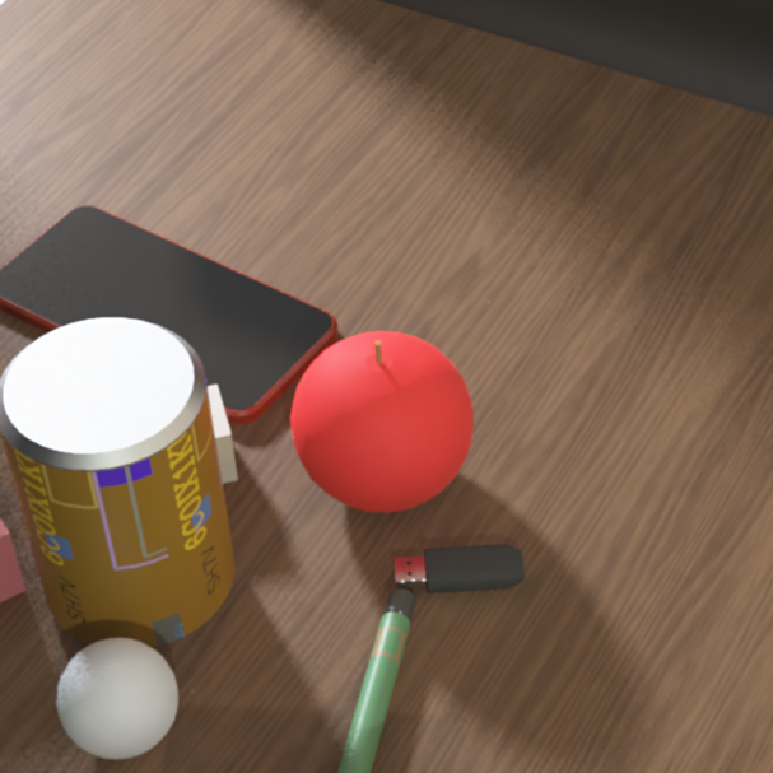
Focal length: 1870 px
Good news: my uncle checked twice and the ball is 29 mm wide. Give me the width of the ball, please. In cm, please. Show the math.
Physical size ≈ 2.9 cm, as given
There's nothing to calculate: the width is 2.9 cm.
